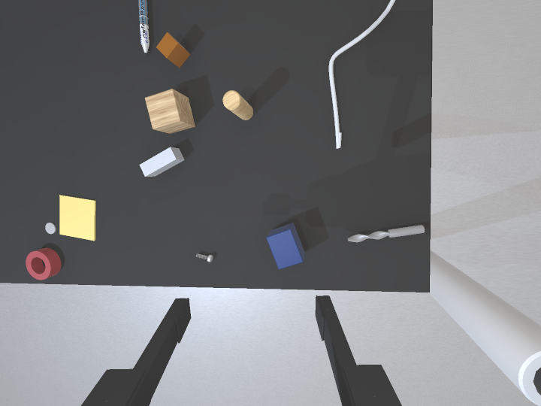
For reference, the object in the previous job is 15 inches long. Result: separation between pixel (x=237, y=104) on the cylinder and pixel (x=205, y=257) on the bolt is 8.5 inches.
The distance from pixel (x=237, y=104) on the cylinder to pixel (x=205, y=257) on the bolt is 8.5 inches.
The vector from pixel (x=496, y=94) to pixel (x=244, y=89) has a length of 35.9 inches.
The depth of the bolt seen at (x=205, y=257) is 14.2 inches.
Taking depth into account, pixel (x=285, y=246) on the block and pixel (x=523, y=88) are 39.4 inches apart.
